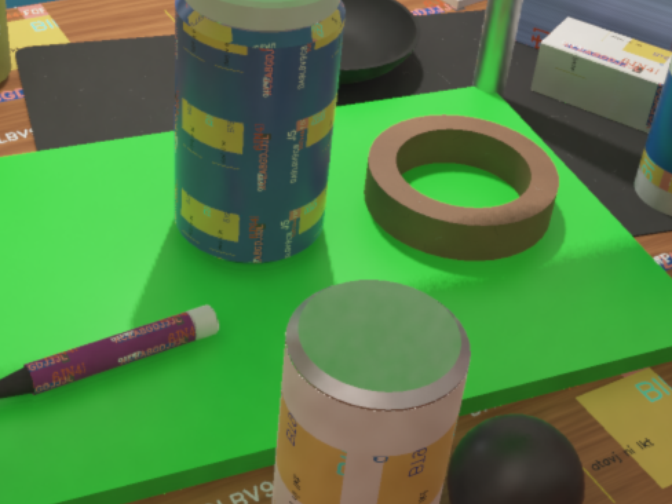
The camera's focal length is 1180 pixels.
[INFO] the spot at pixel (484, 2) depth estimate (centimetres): 89.6
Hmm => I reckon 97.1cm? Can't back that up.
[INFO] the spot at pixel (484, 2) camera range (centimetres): 89.6
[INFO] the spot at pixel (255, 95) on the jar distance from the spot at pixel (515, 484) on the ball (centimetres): 20.9
